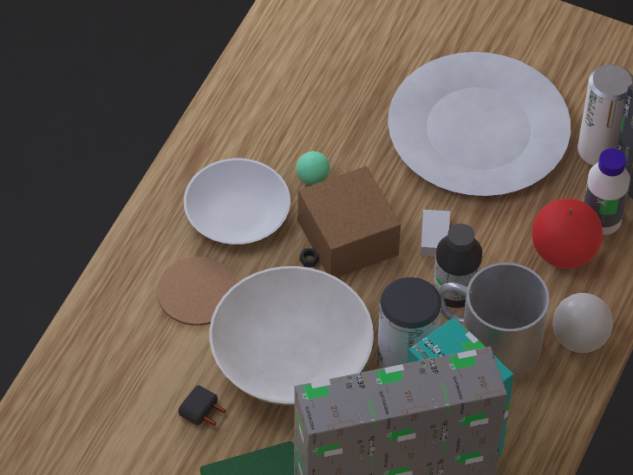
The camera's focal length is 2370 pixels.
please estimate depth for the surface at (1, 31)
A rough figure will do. approx. 13 ft
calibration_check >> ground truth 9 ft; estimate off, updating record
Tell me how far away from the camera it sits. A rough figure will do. 9 ft
